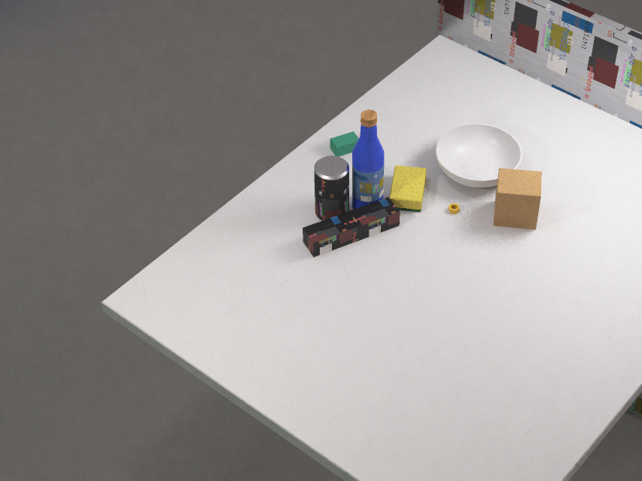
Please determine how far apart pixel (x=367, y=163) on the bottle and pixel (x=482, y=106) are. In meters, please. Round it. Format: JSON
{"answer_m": 0.4}
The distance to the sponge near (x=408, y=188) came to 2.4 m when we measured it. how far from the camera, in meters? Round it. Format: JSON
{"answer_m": 2.4}
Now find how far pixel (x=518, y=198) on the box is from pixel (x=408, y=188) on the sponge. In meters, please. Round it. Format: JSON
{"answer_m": 0.2}
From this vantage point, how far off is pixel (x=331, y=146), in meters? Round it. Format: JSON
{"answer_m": 2.5}
